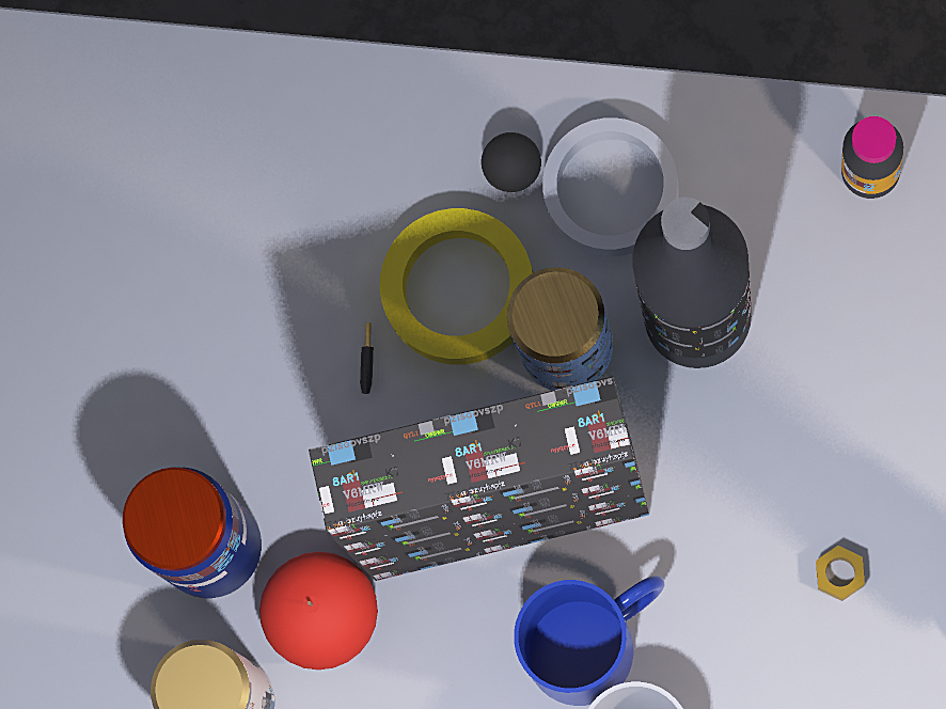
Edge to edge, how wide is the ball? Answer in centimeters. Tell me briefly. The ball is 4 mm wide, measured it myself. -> It looks closer to 4 centimeters, so I'd double-check that 4 mm.
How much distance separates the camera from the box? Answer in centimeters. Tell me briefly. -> It's roughly 210 centimeters from the lens.
